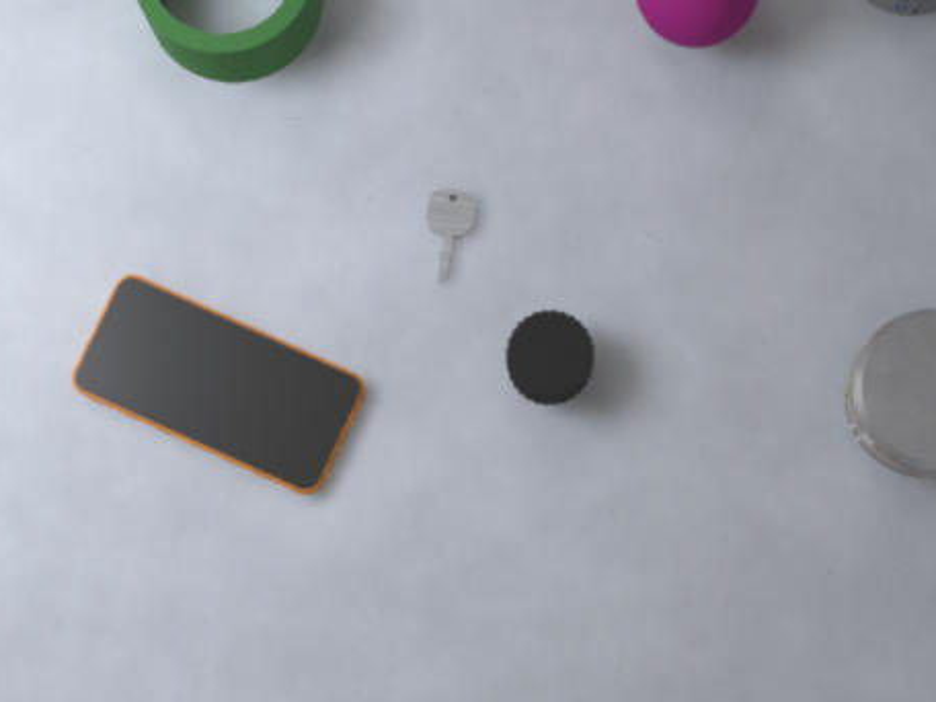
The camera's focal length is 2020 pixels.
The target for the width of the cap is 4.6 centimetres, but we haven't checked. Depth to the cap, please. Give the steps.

Real size ≈ 4.4 cm
Endpoints: (508, 358), (594, 358)
Size in pixels = 594 - 508 = 86 px
Depth = focal length · real size / size in pixels = 2020 · 4.4 / 86 = 103.3 cm
